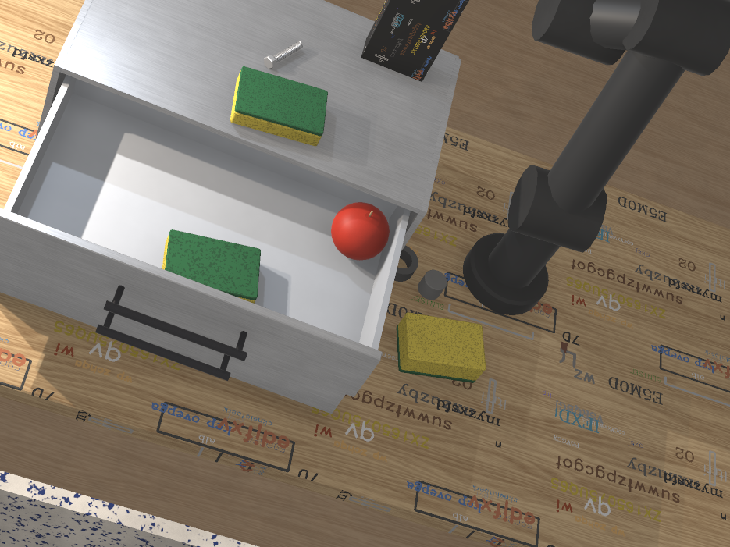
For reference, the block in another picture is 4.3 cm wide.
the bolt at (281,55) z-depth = 178 cm
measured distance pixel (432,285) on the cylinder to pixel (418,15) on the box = 38 cm
